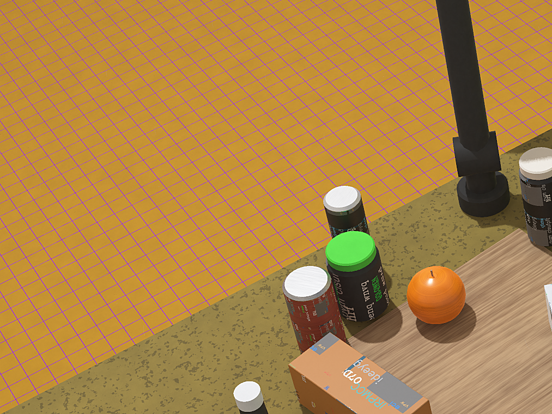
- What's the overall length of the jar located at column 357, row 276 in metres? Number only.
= 0.13
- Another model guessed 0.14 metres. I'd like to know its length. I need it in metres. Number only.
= 0.13
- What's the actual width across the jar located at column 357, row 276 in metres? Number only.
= 0.07
